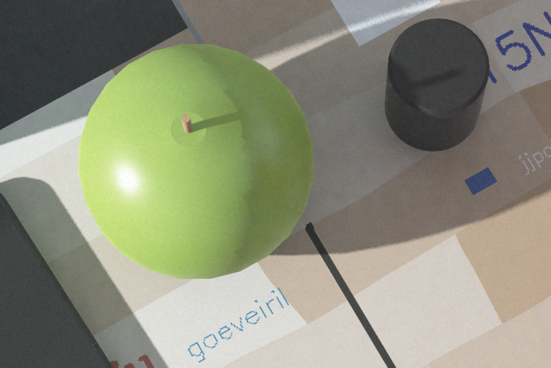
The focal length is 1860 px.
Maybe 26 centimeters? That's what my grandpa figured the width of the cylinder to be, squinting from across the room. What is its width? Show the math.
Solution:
Depth ≈ 56.6 cm
Edges: (386, 77), (485, 91)
Span in the image = √((485 − 386)² + (91 − 77)²) = 100 px
Actual span = depth × span in the image ÷ focal length = 56.6 × 100 ÷ 1860 = 3.0 cm
